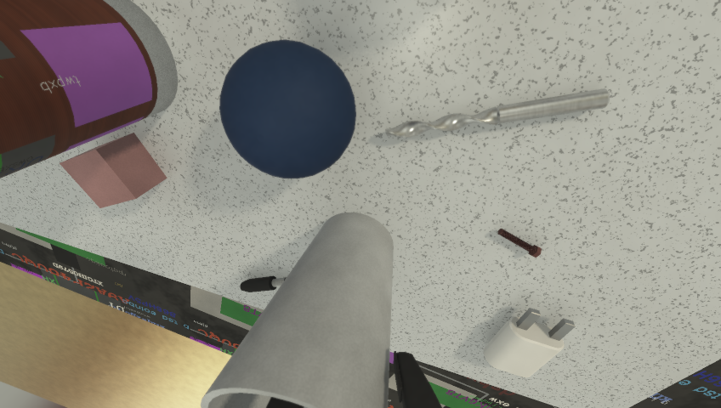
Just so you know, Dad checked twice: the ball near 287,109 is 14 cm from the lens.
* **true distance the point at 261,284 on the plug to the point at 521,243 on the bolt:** 24.6 cm
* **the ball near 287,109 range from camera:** 14 cm
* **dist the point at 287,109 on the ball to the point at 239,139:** 3.2 cm
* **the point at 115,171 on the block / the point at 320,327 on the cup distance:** 21 cm
